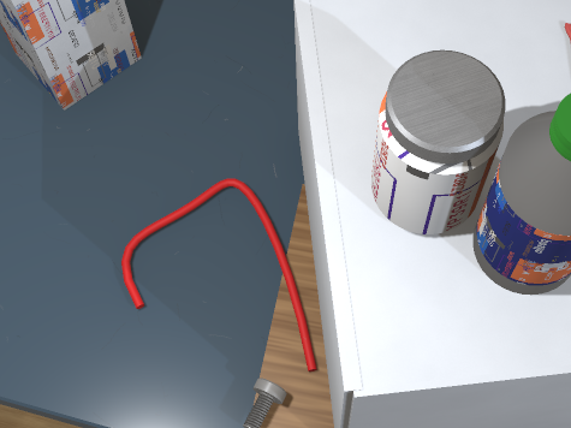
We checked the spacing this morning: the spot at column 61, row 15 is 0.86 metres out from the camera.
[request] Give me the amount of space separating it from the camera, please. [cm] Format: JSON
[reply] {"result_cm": 86}
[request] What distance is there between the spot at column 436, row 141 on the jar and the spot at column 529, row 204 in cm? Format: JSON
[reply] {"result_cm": 6.4}
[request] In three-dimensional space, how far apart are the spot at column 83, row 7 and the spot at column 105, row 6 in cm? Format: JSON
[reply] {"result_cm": 2.6}
